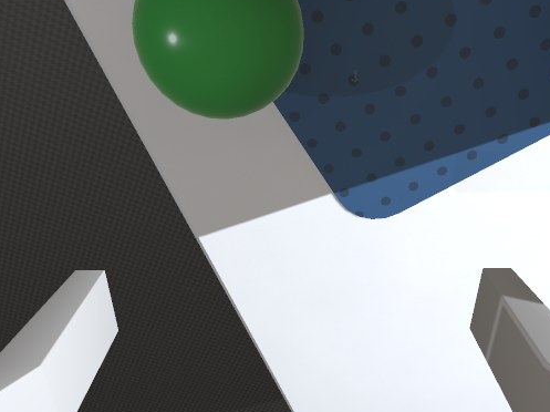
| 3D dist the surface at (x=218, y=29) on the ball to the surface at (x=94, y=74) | 998 mm. |
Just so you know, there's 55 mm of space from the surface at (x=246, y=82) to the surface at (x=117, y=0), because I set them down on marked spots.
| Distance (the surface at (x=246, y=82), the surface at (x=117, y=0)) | 55 mm. |
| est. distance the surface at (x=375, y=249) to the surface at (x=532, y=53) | 79 mm. |
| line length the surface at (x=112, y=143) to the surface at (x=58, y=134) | 122 mm. |
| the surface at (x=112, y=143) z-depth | 1042 mm. |
